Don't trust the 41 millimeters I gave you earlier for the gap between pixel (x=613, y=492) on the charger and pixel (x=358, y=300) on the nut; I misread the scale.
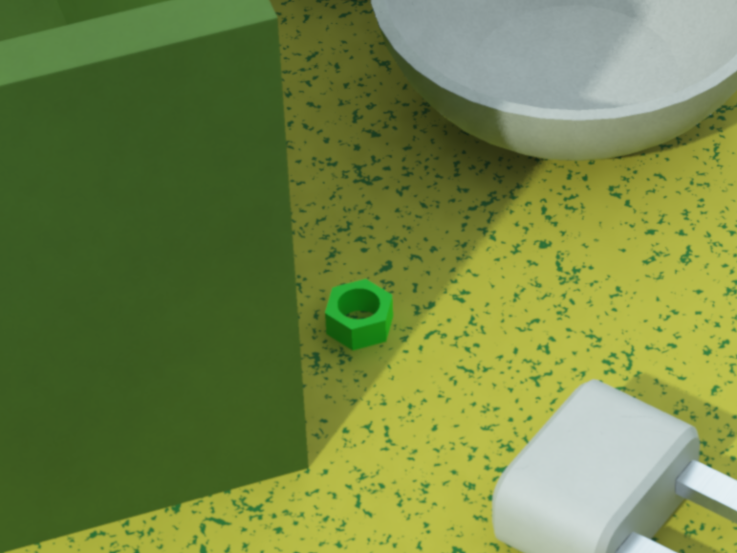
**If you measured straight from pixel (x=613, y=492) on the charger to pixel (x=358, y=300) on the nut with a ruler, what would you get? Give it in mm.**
86 millimeters

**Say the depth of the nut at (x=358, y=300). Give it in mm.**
697 millimeters

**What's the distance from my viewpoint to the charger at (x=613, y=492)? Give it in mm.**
636 millimeters

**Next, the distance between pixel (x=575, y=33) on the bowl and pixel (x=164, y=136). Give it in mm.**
181 millimeters

